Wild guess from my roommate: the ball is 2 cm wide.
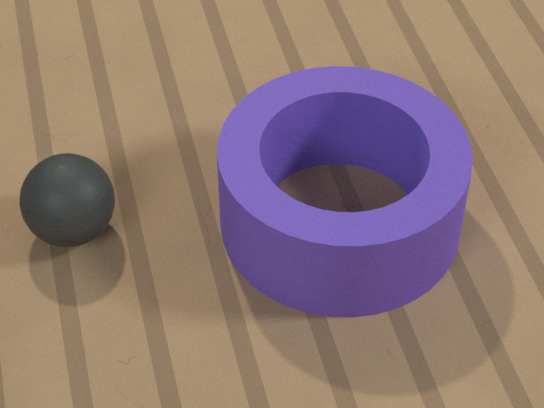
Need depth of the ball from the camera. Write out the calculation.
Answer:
Physical span ≈ 4.1 cm
Edges: (21, 188), (112, 211)
Span in pixels = √((112 - 21)² + (211 - 188)²) = 94 px
Focal length ≈ 1130 px
Depth = focal length · physical span / span in pixels = 1130 · 4.1 / 94 = 49.3 cm
